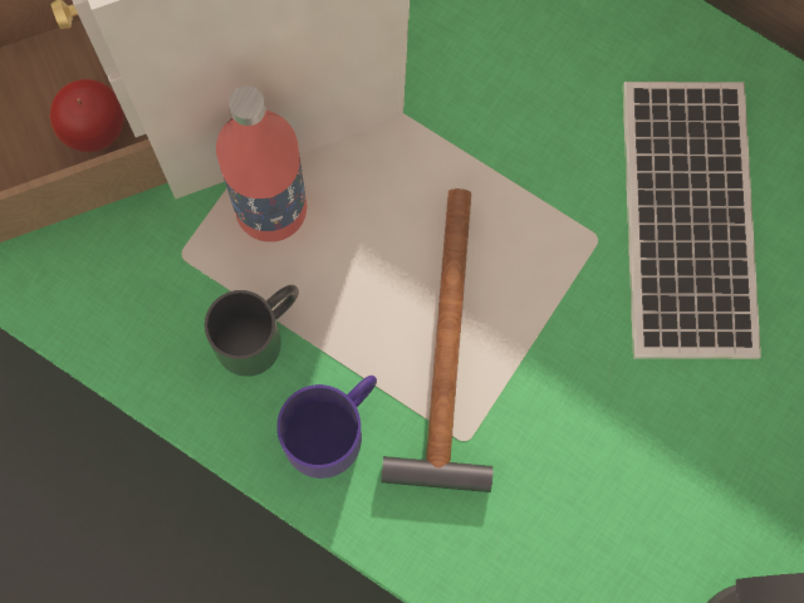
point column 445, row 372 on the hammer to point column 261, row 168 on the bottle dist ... 1 ft
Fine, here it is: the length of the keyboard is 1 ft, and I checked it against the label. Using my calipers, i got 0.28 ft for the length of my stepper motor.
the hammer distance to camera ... 5 ft
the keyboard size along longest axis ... 1 ft
